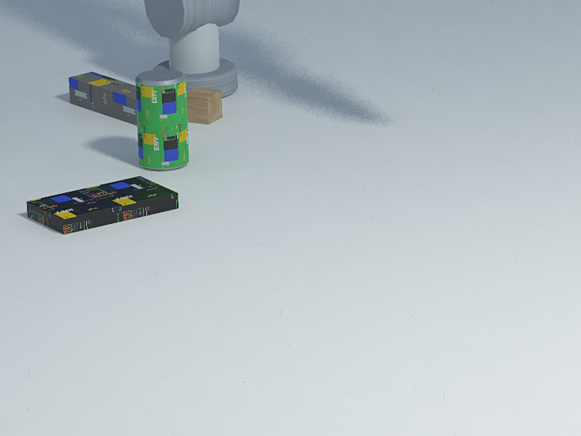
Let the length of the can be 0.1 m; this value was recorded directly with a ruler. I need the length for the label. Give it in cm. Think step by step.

Actual size = 10.0 cm, as given
So the length is 10.0 cm.
